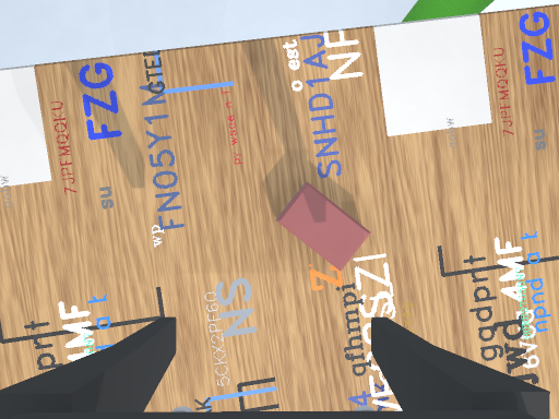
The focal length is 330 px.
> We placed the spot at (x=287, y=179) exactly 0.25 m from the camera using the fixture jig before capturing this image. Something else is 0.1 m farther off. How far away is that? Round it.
0.35 m
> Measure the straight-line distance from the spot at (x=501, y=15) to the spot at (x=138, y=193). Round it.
0.31 m
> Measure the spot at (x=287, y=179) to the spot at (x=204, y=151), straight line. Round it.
0.07 m
